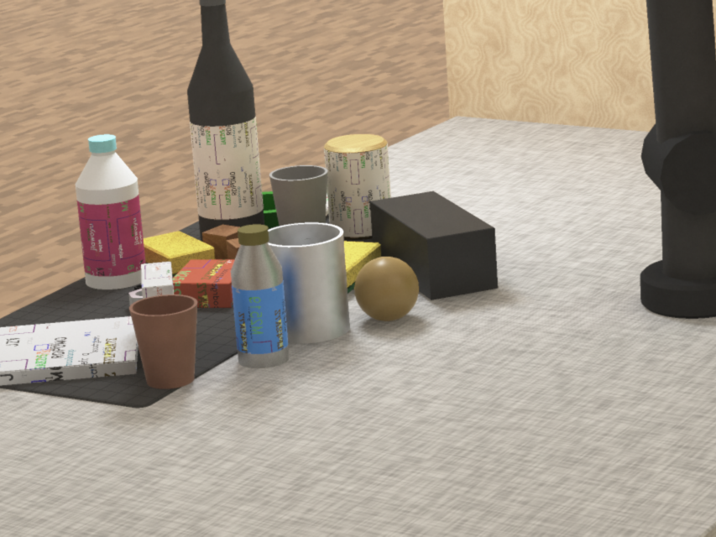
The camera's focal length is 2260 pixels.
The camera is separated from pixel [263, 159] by 554 centimeters.
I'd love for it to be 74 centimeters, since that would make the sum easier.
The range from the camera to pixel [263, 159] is 554 centimeters.
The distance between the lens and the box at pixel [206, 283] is 241 centimeters.
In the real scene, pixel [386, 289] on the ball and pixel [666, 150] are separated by 32 centimeters, point to point.
